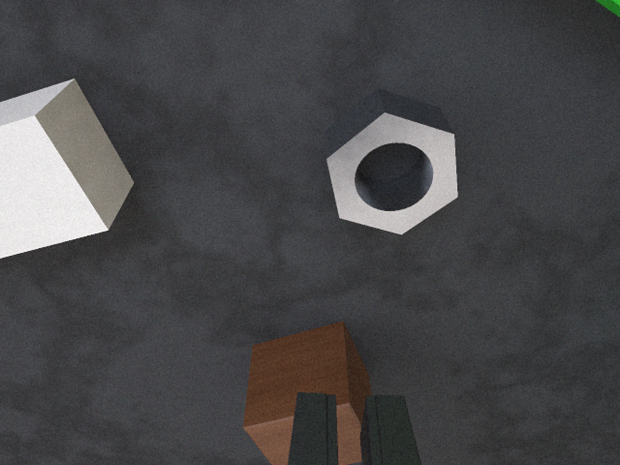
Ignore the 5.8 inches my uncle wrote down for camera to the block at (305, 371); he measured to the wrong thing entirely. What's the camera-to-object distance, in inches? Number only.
6.9
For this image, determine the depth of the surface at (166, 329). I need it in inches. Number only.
7.5
